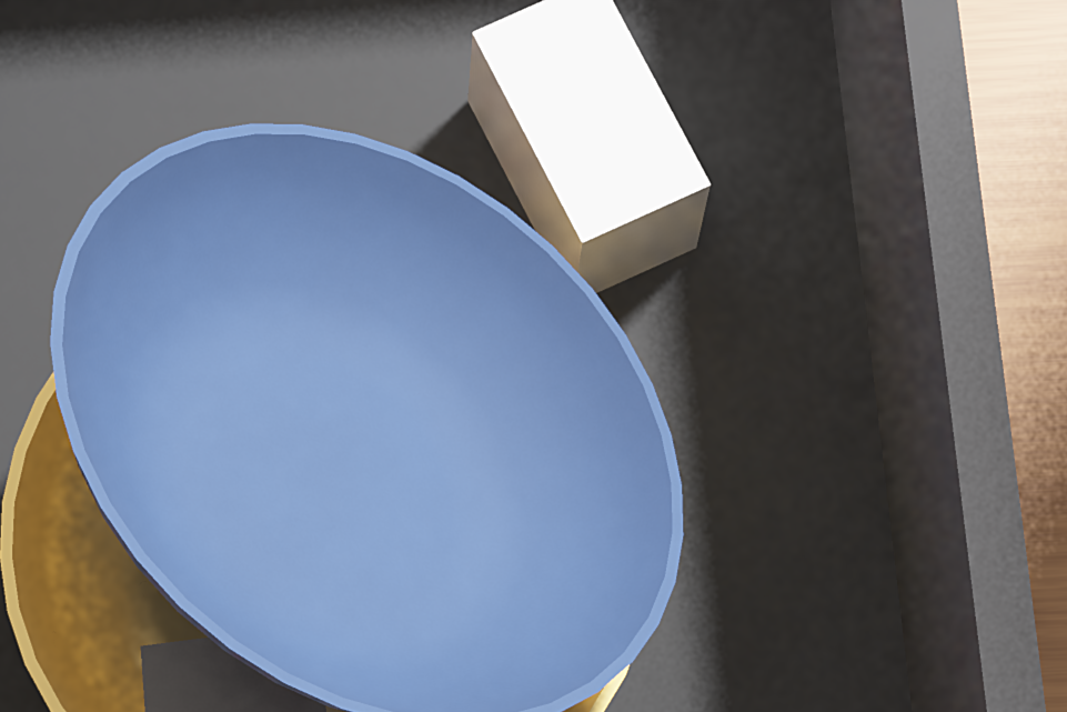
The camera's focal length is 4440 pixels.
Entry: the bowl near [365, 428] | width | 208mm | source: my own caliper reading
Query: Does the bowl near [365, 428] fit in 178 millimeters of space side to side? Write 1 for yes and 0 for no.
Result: 0
